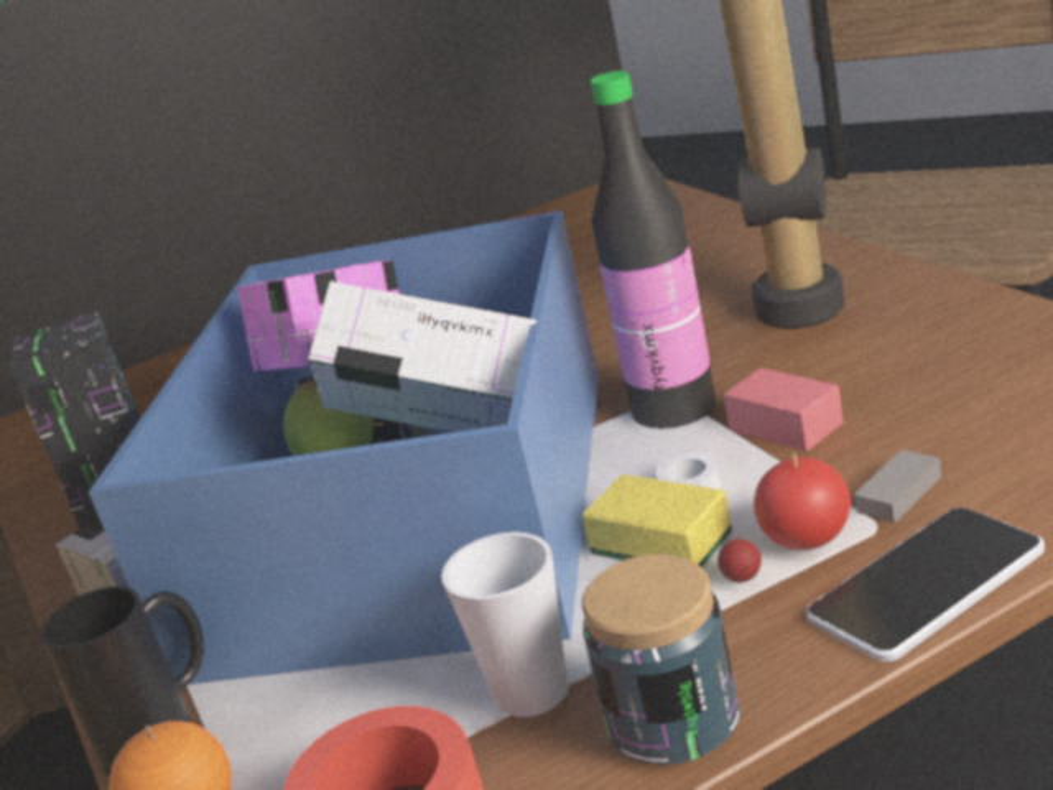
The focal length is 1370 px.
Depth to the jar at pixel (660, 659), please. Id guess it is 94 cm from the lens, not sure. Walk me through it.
Physical size ≈ 12.4 cm
Opposite edges: (635, 557), (686, 761)
Apparent size = sqrt((686 - 635)^2 + (761 - 557)^2) = 210 px
Depth = focal length * physical size / apparent size = 1370 * 12.4 / 210 = 80.9 cm
